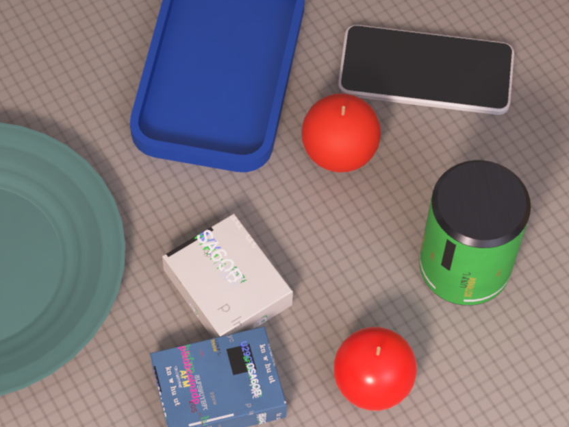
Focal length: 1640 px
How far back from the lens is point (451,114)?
1.38 m
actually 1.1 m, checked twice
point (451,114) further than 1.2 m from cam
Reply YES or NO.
NO
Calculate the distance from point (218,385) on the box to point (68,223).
0.15 m
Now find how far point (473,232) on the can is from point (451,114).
0.16 m
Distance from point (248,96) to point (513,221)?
0.23 m
